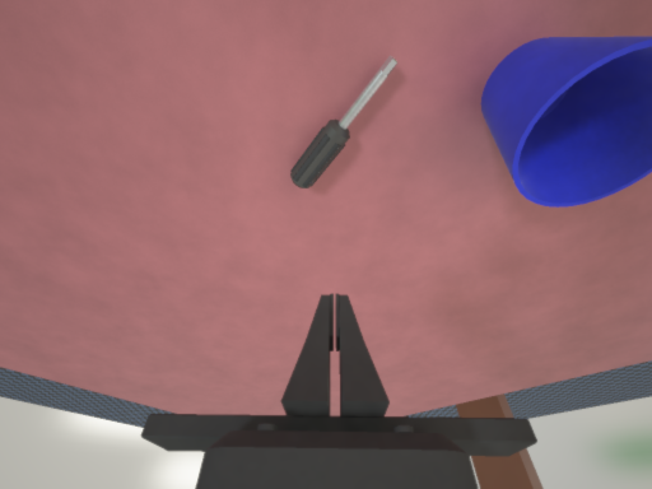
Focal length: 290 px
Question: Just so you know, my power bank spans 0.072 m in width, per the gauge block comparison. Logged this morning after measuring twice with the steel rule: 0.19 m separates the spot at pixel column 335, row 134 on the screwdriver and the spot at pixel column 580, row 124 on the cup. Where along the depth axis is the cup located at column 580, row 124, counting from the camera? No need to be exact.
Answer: 0.23 m

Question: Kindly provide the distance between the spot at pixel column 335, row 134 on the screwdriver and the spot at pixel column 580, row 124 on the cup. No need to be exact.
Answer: 0.19 m

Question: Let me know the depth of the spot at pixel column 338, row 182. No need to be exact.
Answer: 0.3 m

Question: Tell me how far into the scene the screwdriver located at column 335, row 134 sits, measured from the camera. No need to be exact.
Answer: 0.24 m

